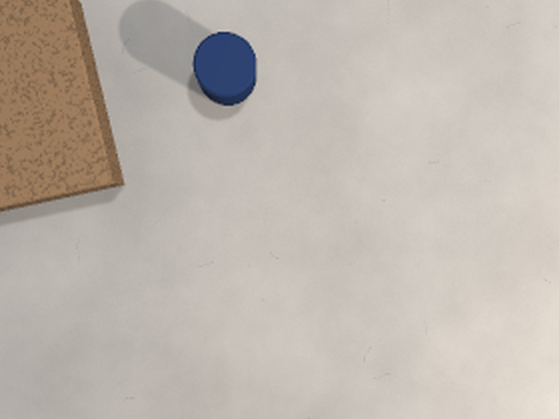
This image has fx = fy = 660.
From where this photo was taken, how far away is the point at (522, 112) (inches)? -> 13.5 inches.
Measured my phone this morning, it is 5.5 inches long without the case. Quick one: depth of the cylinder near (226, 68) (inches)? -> 12.1 inches.
